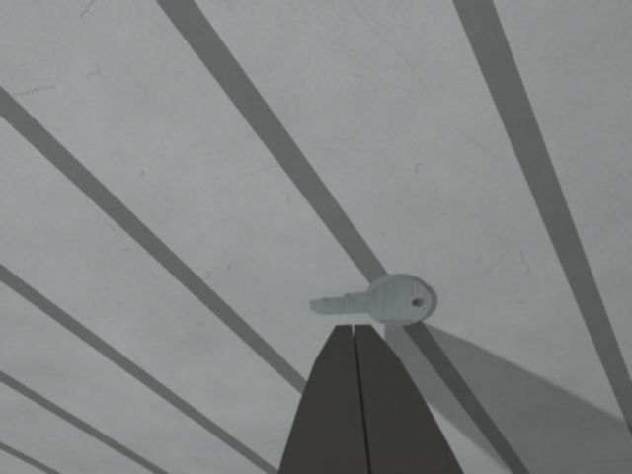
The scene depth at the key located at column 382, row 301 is 143 mm.
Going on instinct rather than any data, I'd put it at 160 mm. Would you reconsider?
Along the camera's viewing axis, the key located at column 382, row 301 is 143 mm out.
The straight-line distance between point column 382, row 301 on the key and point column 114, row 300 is 92 mm.
